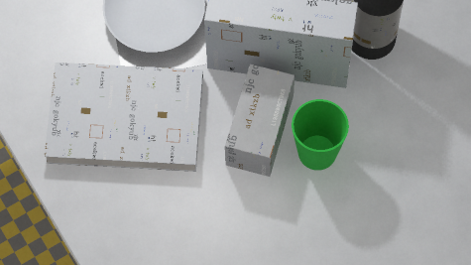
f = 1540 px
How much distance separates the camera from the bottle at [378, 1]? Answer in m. 2.21 metres.
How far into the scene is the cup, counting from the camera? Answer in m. 2.32 metres.
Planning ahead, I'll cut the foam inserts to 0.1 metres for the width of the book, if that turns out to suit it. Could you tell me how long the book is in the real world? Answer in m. 0.23 metres.
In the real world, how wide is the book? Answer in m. 0.16 metres.
